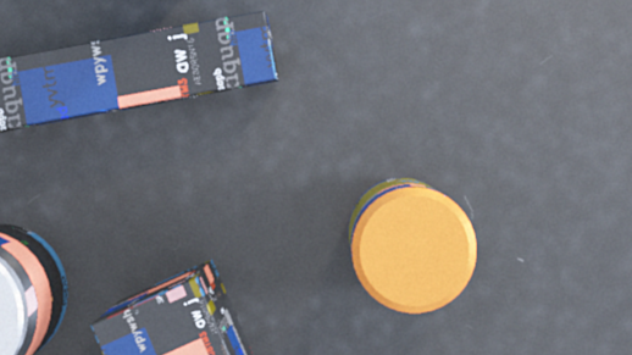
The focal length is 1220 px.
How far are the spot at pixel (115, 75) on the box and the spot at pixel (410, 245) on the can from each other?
212 millimeters.

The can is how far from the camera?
647 millimeters.

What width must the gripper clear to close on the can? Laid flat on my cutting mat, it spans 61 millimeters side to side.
61 millimeters.

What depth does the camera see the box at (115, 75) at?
683 millimeters.

